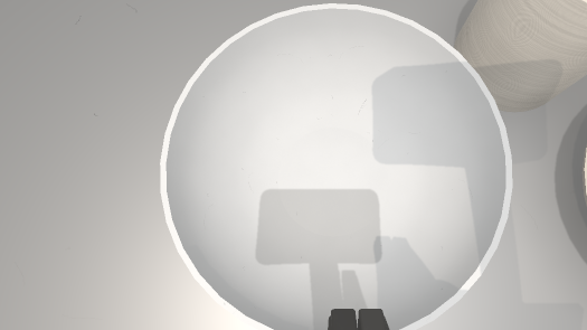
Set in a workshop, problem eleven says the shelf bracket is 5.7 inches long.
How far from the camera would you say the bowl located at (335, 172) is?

About 10.1 inches.

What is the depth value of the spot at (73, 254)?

About 10.4 inches.

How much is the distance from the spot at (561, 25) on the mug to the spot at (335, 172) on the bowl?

About 5.5 inches.

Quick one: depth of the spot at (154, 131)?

About 10.9 inches.

